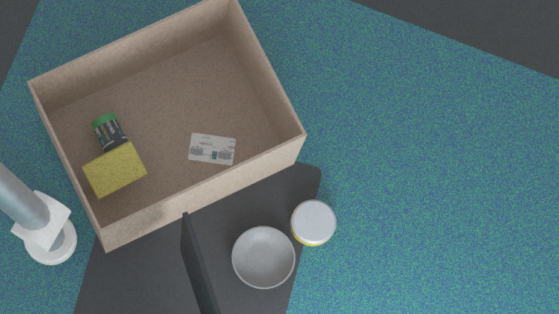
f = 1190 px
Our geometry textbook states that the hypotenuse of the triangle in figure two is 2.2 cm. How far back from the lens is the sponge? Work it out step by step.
Real size ≈ 6.9 cm
Endpoints: (105, 153), (122, 186)
Size in pixels = √((122 - 105)² + (186 - 153)²) = 37 px
Distance from the camera = focal length · real size / size in pixels = 1190 · 6.9 / 37 = 221.9 cm
